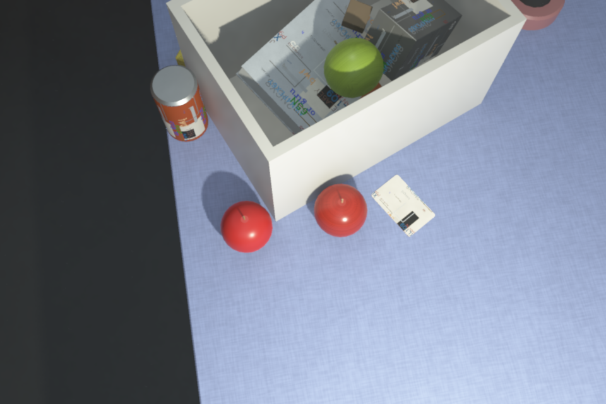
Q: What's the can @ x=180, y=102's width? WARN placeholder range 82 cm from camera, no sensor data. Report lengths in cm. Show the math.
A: Distance ≈ 90.4 cm
Opposite edges: (159, 110), (201, 96)
Apparent size = √((201 − 159)² + (110 − 96)²) = 44 px
Focal length ≈ 640 px
Physical size = distance × apparent size ÷ focal length = 90.4 × 44 ÷ 640 = 6.2 cm
